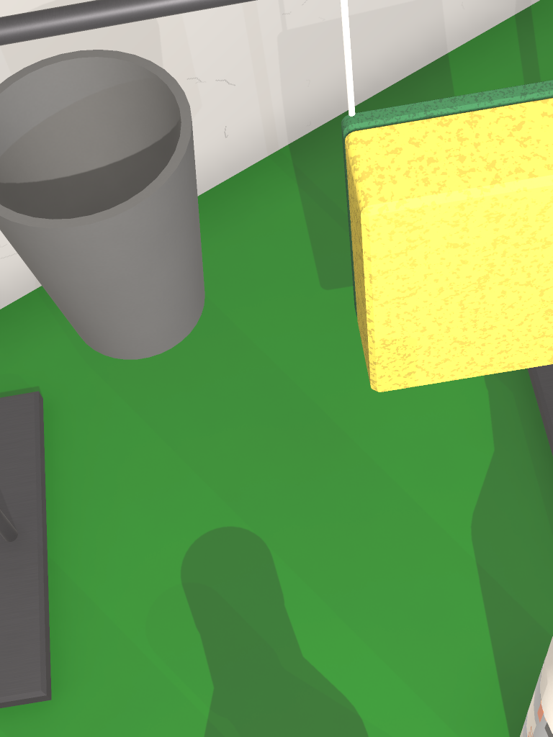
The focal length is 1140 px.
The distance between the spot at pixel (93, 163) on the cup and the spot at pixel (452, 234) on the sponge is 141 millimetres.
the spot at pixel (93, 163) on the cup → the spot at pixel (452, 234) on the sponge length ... 141 millimetres
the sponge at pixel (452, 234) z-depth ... 399 millimetres
